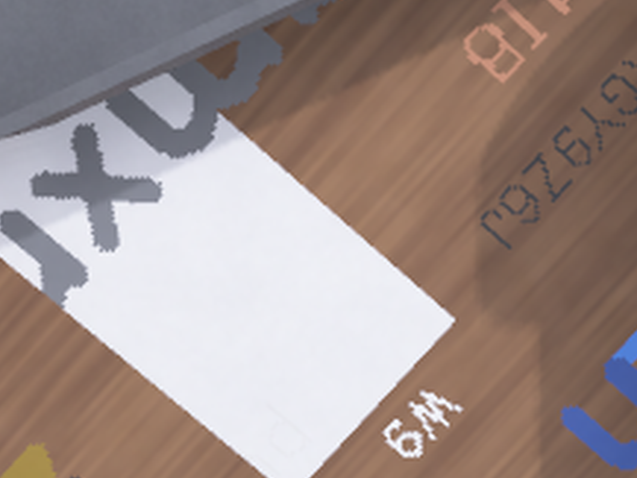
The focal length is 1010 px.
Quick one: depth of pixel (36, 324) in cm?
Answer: 15.7
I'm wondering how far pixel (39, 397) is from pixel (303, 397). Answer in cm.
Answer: 4
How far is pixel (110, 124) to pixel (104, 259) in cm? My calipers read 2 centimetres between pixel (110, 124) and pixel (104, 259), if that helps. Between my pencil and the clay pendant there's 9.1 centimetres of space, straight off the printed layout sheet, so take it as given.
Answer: 2
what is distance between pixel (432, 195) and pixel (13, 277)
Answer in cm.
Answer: 6.3
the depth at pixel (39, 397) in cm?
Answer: 15.9
